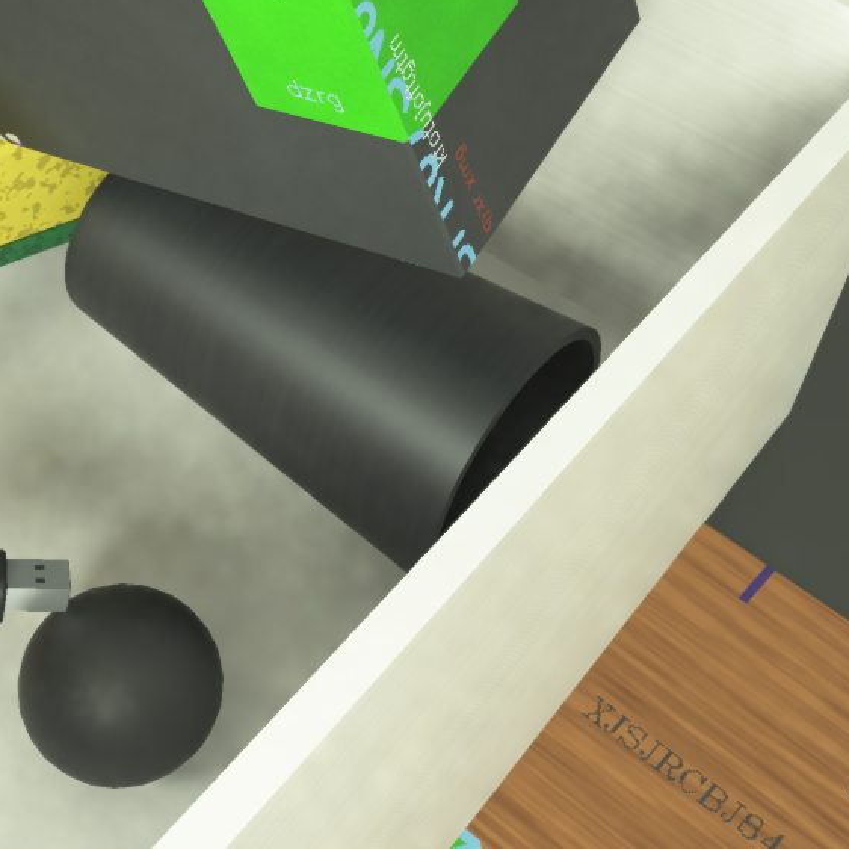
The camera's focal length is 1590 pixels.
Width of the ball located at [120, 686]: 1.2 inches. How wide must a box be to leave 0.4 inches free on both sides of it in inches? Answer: 2
